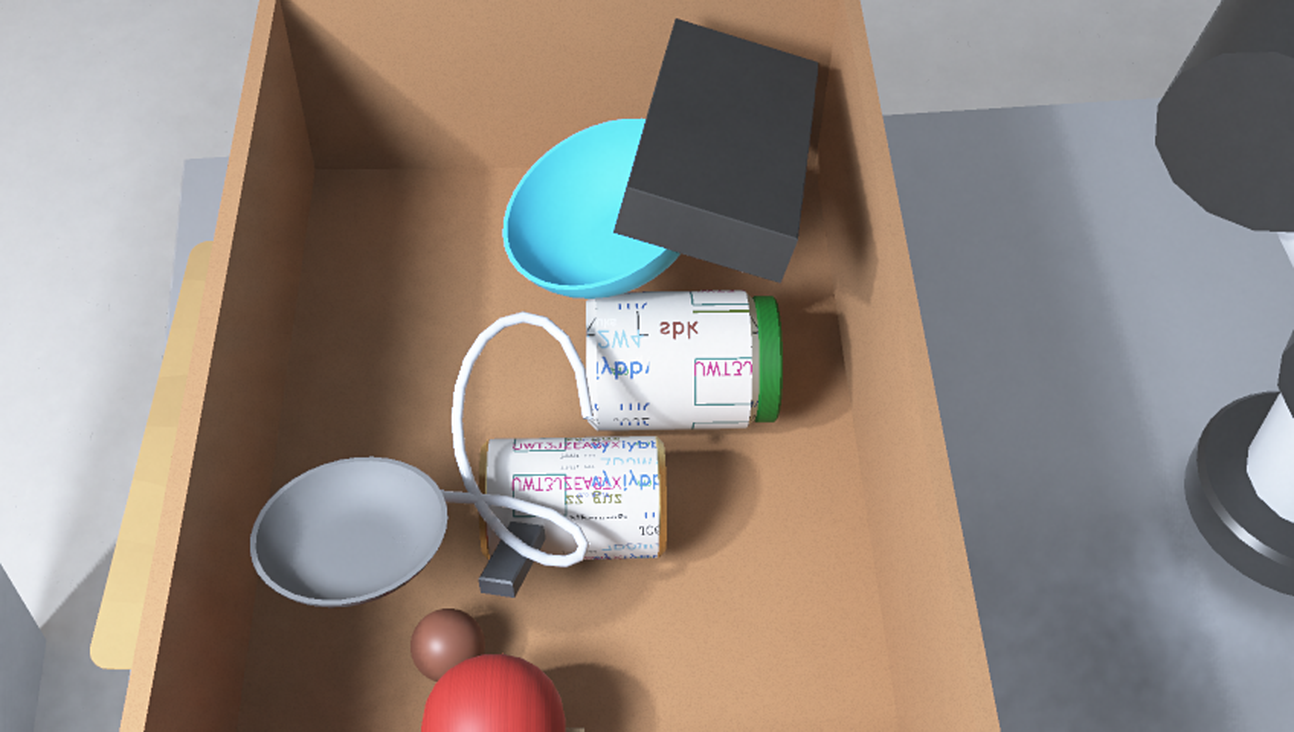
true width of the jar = 12 cm
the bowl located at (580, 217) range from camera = 102 cm
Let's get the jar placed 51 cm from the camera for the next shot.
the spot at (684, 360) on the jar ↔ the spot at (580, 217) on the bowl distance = 14 cm
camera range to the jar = 94.3 cm
